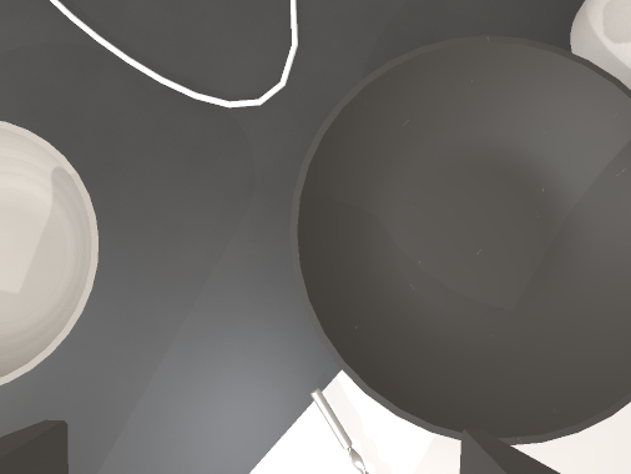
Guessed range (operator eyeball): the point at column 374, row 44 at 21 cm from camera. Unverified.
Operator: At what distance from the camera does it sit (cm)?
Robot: 23.4
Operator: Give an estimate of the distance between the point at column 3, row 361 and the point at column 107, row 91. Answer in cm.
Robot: 13.6
